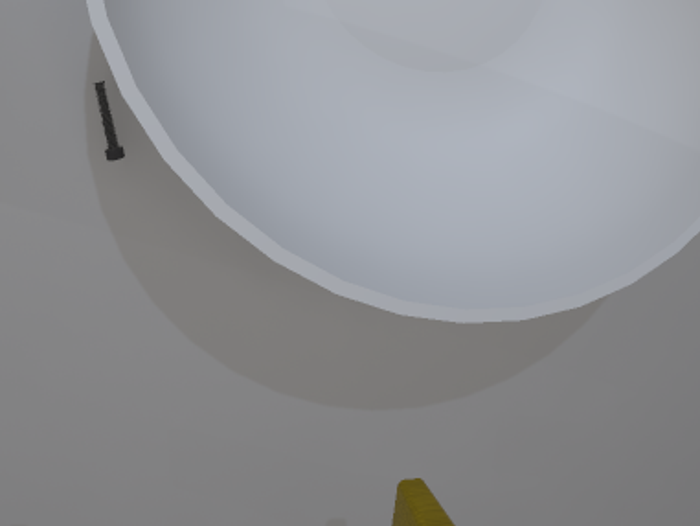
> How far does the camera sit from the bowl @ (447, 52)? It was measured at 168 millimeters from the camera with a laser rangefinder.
168 millimeters
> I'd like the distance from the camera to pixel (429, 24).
165 millimeters
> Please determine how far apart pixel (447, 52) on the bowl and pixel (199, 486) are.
139 millimeters
